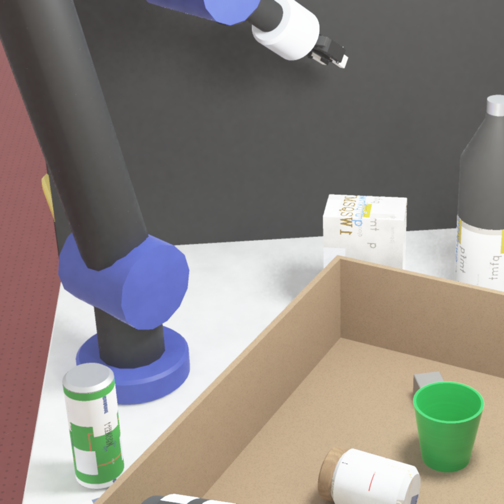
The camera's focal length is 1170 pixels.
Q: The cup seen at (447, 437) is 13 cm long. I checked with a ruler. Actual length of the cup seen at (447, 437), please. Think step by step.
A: True size = 13.0 cm (as stated)
No estimate is needed, so the answer is 13.0 cm.
